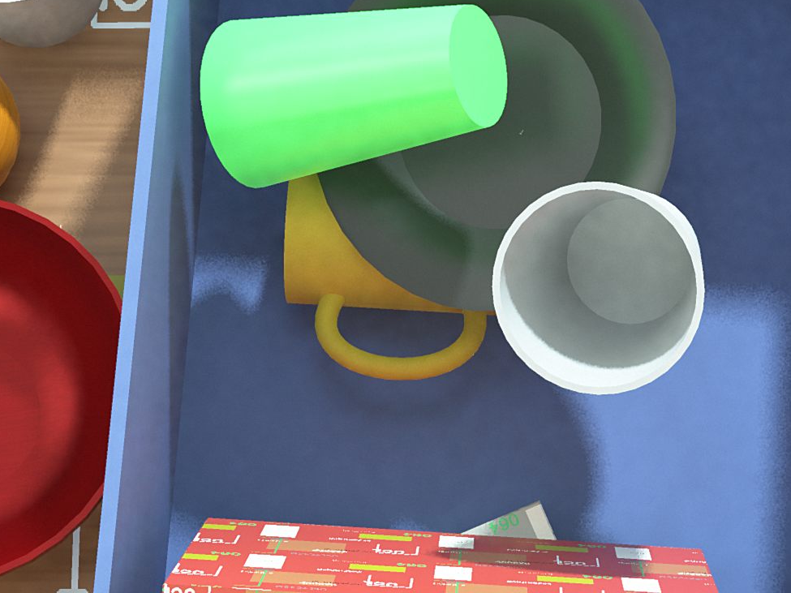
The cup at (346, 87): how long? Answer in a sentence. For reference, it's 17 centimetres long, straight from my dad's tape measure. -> The overall length of the cup at (346, 87) works out to 17 centimetres.
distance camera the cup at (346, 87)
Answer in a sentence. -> The cup at (346, 87) sits 157.9 centimetres from the camera.
